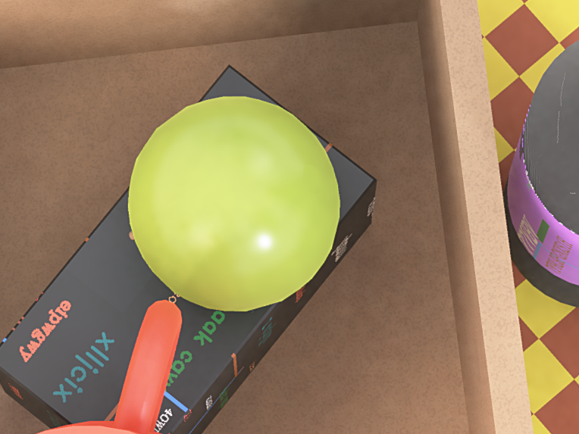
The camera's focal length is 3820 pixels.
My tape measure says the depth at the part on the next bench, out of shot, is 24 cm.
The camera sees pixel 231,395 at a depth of 119.7 cm.
